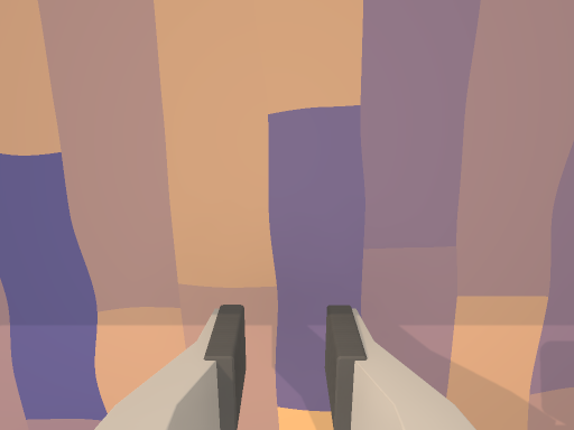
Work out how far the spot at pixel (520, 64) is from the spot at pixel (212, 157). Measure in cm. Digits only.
10
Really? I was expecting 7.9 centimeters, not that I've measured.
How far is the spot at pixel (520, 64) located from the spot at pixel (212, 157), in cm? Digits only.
10
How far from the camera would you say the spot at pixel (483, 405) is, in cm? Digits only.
15.5
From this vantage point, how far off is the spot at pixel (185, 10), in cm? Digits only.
12.1
